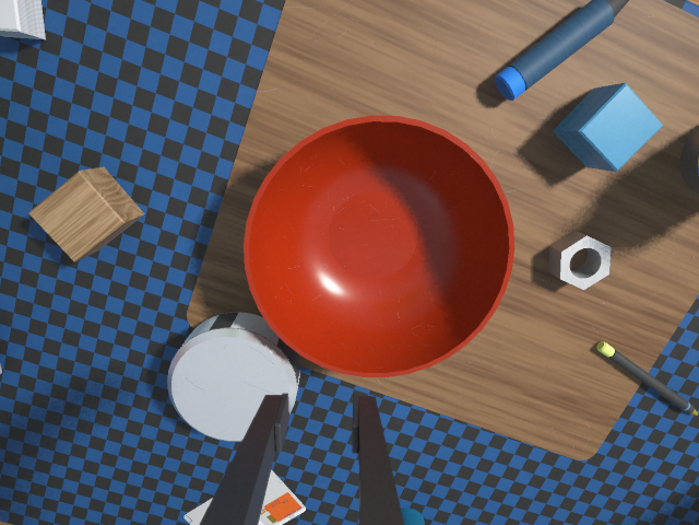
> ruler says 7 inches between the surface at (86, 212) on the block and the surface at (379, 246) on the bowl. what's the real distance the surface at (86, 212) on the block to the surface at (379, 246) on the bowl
7 inches.
